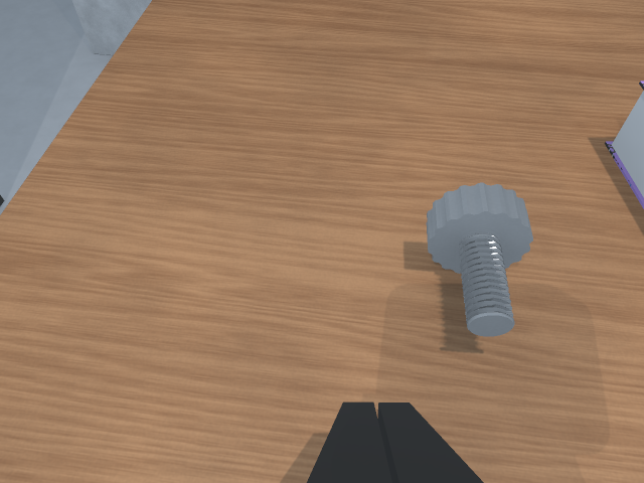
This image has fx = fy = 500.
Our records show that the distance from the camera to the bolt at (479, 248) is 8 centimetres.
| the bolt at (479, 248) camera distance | 8 centimetres |
